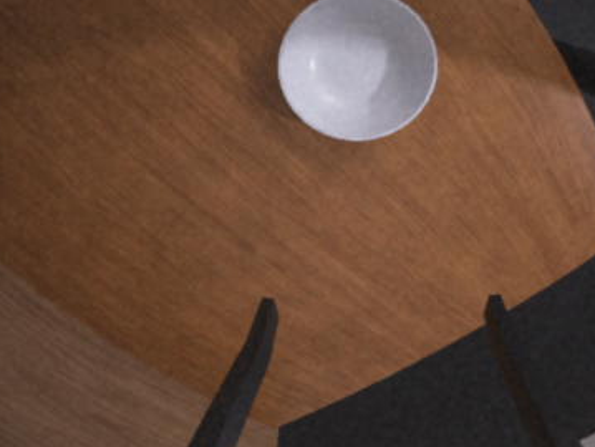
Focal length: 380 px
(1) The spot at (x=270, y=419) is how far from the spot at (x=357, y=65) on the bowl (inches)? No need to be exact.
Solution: 29 inches
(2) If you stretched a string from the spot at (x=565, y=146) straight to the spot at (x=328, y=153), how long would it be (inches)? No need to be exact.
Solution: 11 inches
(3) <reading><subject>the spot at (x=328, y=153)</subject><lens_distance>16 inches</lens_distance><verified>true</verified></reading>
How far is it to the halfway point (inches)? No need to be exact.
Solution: 8 inches
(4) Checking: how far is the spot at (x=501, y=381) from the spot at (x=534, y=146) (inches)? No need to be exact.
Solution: 93 inches
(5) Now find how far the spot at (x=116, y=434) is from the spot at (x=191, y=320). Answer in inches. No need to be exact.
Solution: 10 inches
